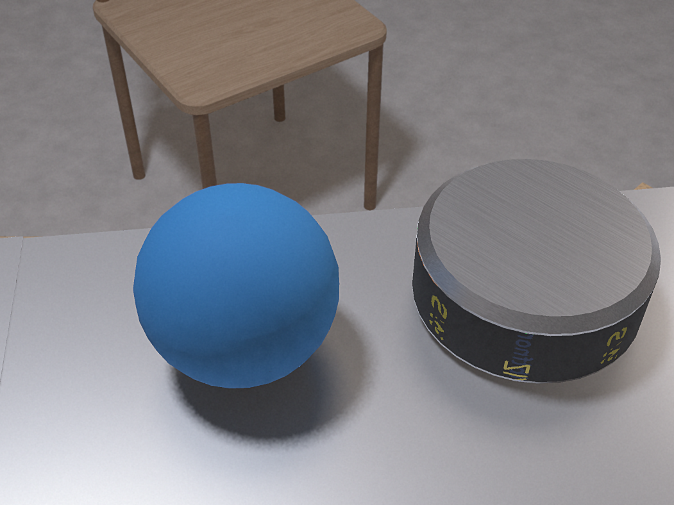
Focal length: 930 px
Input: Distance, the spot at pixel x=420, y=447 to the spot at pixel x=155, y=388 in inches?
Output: 3.6 inches
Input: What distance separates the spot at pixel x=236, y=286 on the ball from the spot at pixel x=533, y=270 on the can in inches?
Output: 4 inches
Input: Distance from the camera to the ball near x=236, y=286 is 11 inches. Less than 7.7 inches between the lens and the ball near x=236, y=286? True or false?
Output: False
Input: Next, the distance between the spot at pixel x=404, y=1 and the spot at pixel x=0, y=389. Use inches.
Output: 100.9 inches
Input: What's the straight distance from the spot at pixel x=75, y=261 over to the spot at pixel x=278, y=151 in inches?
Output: 75.5 inches
